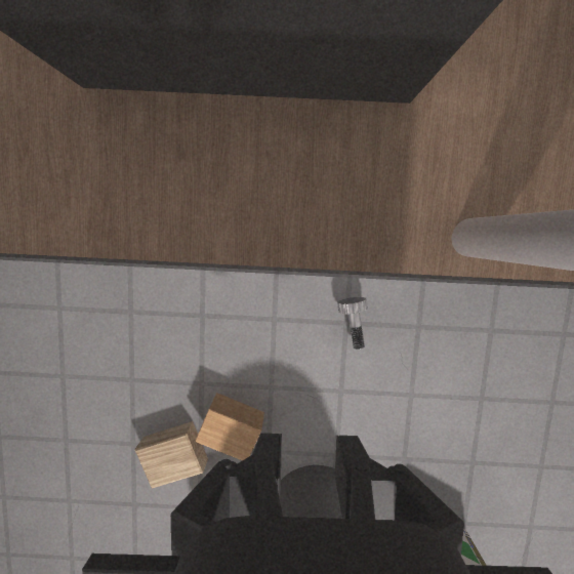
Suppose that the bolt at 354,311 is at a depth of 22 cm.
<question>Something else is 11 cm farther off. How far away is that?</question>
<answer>33 cm.</answer>
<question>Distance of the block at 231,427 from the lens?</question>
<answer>22.7 cm.</answer>
